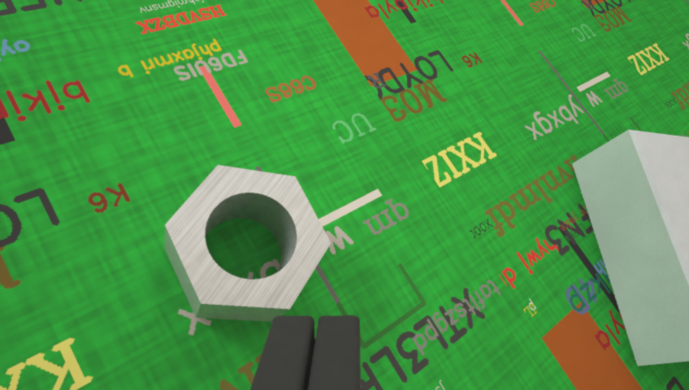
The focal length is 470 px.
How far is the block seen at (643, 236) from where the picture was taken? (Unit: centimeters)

18 cm

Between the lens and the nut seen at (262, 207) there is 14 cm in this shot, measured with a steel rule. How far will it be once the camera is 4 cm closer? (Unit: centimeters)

10 cm

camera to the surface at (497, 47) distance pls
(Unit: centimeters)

23 cm

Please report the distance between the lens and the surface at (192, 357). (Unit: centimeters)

13 cm

